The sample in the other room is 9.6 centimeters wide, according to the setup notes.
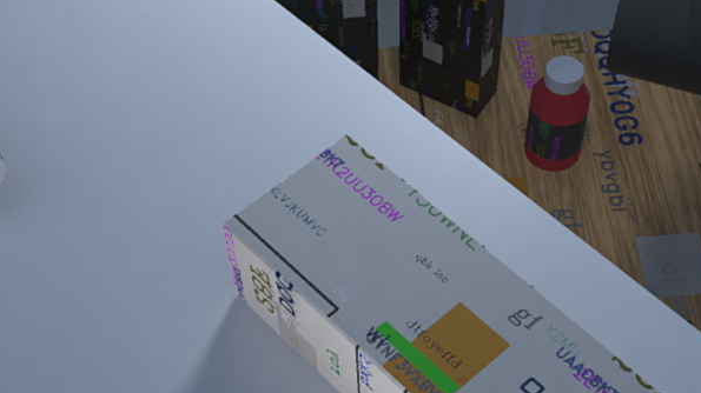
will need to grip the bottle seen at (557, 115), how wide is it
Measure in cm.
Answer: roughly 4.7 centimeters
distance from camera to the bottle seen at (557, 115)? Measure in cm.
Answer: roughly 101 centimeters
